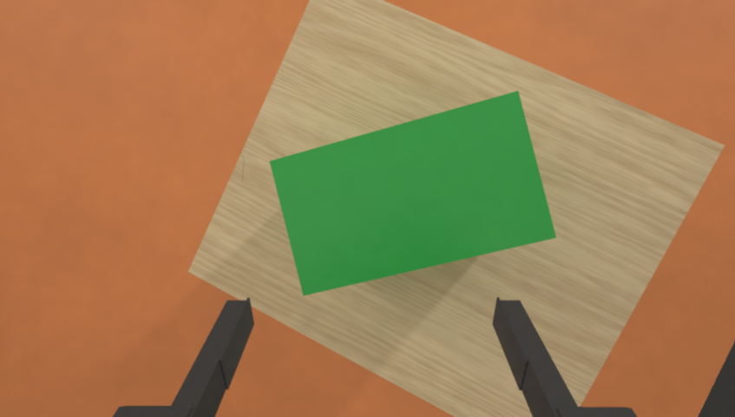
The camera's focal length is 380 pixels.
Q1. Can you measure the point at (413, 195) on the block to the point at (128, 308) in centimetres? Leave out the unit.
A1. 22.4

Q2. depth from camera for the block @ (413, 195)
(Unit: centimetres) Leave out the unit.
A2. 15.2

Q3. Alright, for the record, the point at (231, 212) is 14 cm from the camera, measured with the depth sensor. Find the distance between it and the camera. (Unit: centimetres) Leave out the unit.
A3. 14

